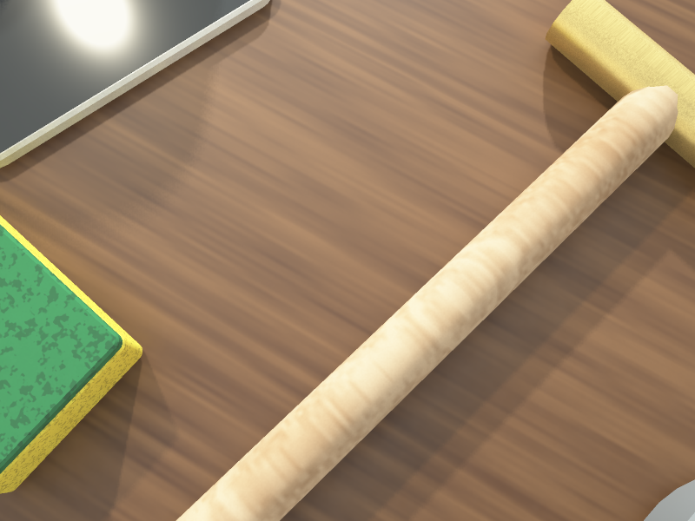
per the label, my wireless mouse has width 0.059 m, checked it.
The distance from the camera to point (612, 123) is 0.263 m.
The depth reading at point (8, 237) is 0.24 m.
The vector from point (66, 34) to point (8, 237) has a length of 0.103 m.
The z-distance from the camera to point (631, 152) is 0.26 m.
